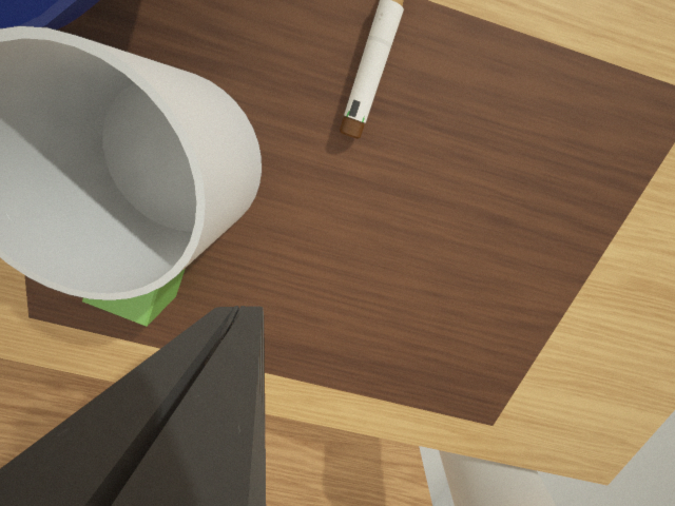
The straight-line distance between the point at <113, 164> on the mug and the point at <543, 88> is 24 centimetres.
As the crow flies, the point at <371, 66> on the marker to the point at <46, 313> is 27 centimetres.
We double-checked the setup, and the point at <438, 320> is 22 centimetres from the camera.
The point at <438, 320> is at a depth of 22 centimetres.
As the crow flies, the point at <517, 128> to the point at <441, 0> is 7 centimetres.
